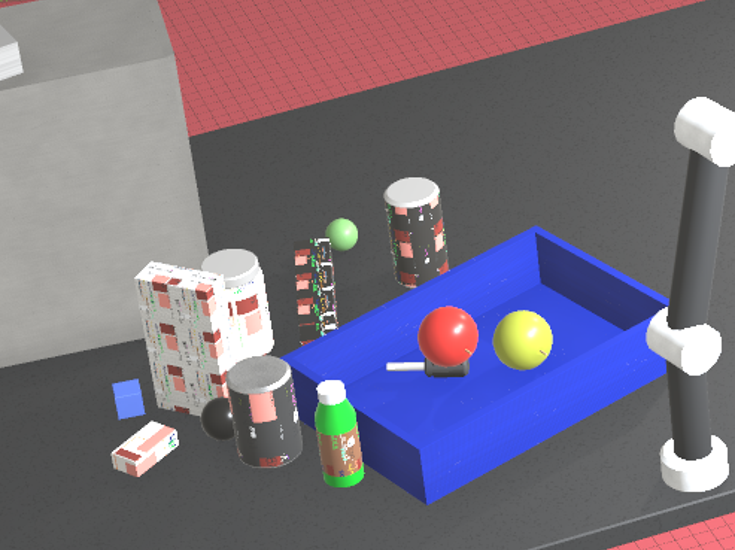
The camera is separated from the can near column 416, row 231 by 4.1 metres.
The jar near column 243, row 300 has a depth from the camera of 4 metres.
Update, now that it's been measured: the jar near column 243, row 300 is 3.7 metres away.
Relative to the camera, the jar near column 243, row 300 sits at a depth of 3.7 metres.
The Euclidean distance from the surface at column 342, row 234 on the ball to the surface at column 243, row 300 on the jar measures 0.2 metres.
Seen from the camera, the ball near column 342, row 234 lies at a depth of 3.9 metres.
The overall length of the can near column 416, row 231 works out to 0.1 metres.
